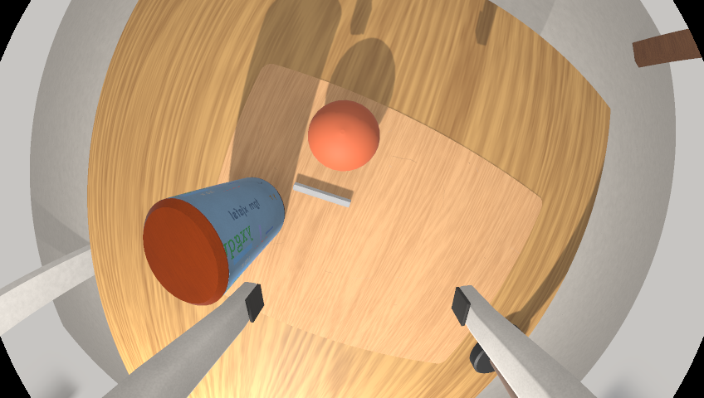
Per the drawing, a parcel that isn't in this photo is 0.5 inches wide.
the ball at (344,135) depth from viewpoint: 6 inches
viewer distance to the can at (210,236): 3.9 inches
